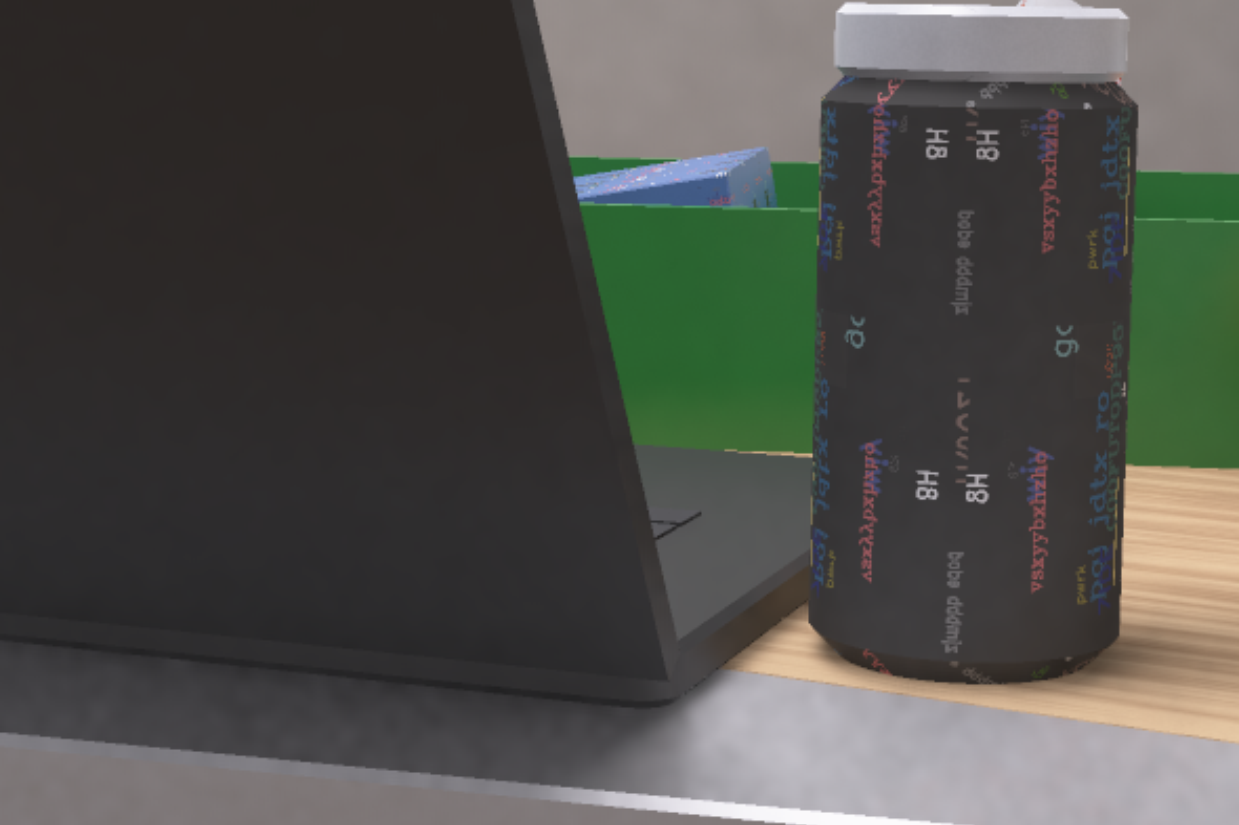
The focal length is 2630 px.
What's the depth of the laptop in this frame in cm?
Around 45.8cm
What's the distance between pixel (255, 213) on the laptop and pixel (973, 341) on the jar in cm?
Around 14.9cm
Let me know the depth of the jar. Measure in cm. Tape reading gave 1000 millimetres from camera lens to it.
100cm
